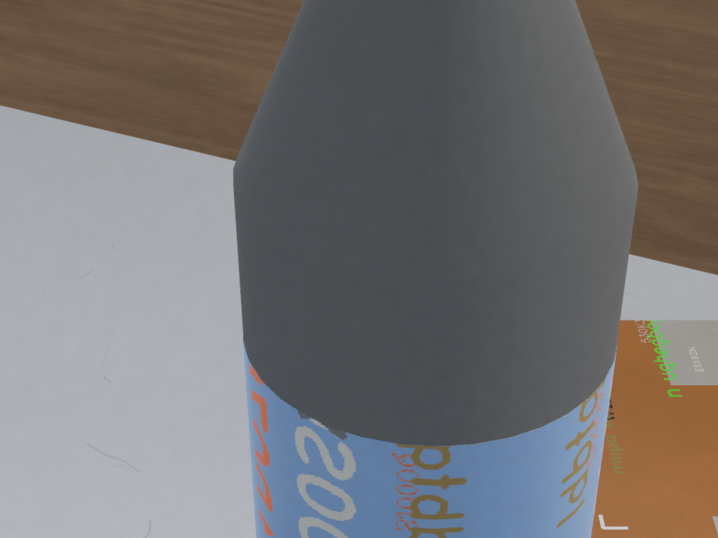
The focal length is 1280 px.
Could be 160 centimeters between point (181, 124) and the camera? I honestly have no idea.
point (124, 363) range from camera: 50 centimeters.
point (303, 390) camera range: 24 centimeters.
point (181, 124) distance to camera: 104 centimeters.
